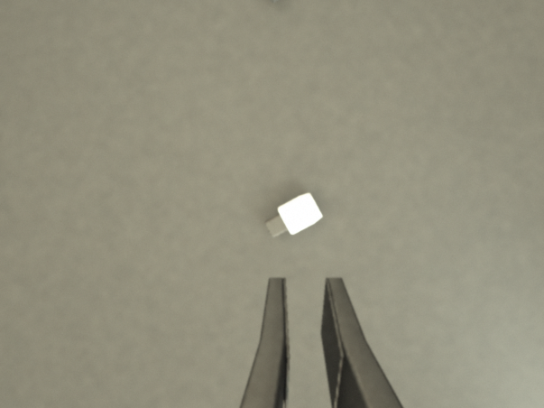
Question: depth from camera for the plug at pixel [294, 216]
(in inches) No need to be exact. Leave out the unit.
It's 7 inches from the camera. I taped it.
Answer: 7

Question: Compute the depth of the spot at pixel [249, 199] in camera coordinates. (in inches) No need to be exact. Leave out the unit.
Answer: 7

